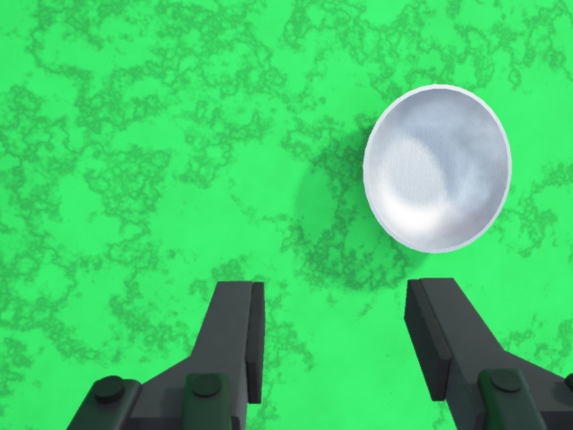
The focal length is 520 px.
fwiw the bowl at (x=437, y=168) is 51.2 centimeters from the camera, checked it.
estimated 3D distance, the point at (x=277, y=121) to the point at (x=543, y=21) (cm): 30.8
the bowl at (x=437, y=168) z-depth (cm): 51.2
